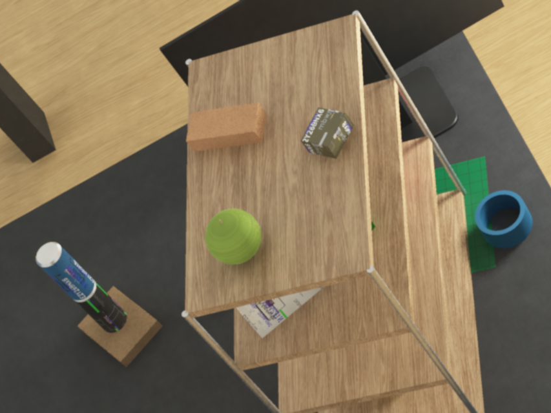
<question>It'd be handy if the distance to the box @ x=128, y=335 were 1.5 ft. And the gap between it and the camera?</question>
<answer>~10.9 ft.</answer>
